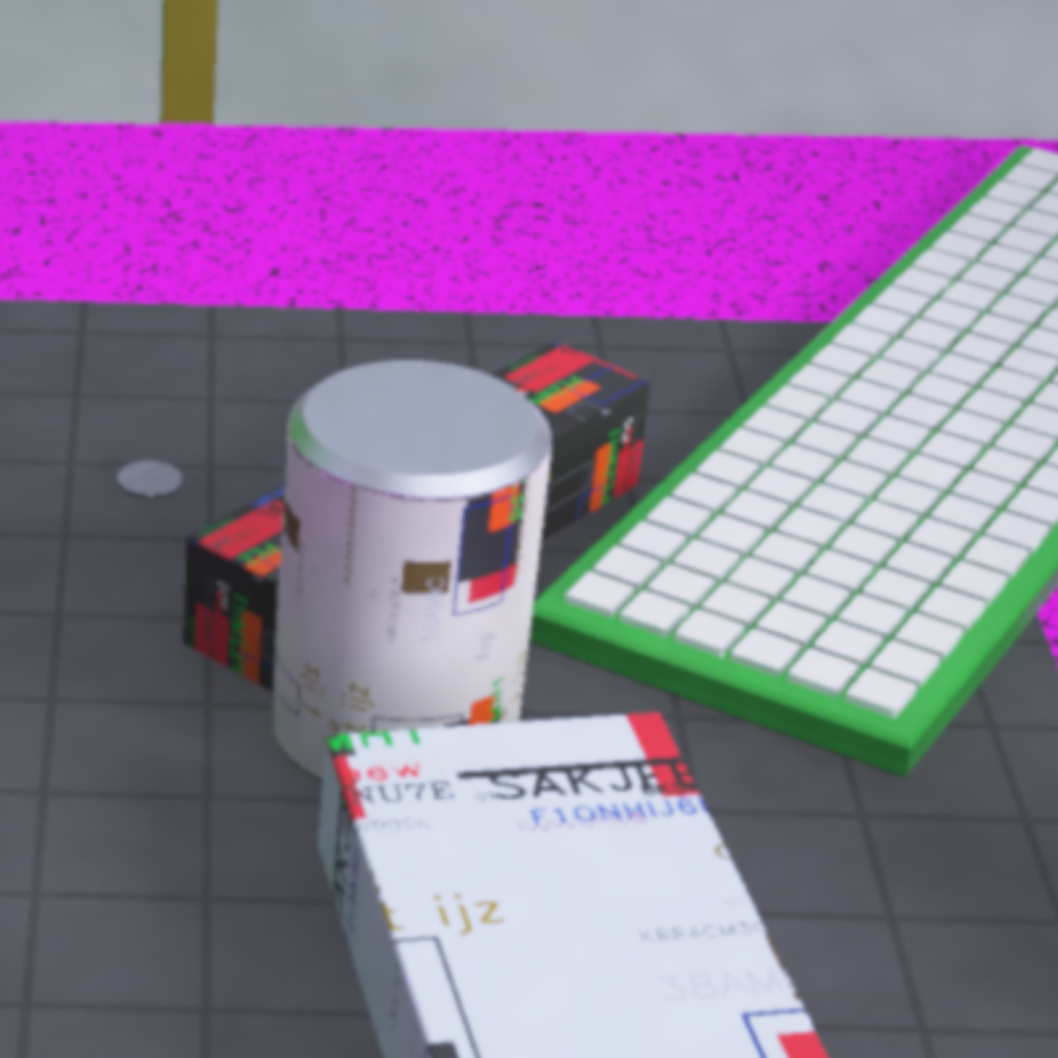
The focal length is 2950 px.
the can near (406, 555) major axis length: 10.6 centimetres
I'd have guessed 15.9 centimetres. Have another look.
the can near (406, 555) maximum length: 10.6 centimetres
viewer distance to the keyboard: 100.4 centimetres
